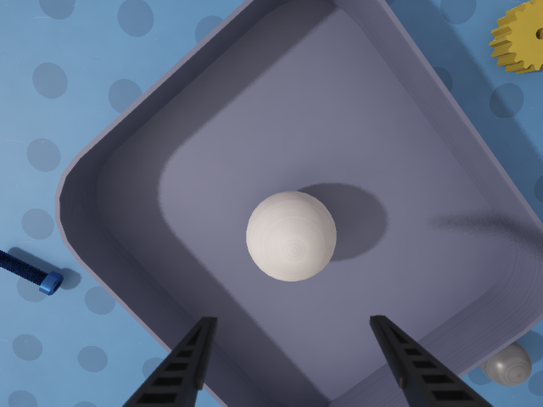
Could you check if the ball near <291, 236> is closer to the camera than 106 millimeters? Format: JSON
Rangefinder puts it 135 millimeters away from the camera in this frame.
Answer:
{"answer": false}
